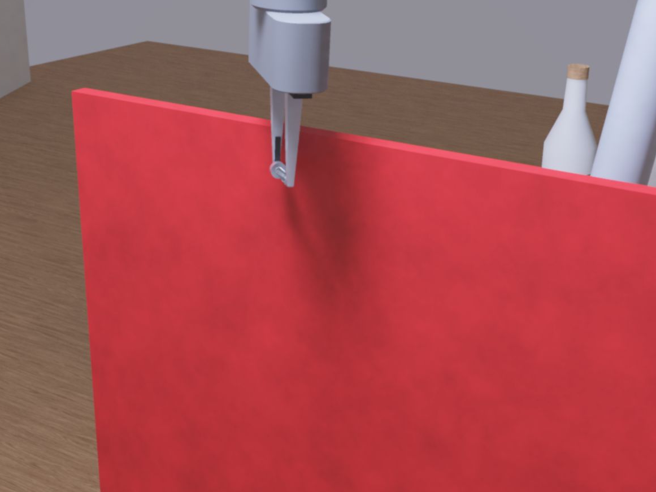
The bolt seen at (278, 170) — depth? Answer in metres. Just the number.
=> 0.973
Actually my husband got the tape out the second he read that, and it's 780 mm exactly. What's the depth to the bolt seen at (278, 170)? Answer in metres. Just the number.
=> 0.78
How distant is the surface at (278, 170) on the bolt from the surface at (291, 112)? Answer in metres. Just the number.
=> 0.064
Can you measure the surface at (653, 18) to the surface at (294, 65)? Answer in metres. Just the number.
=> 0.288
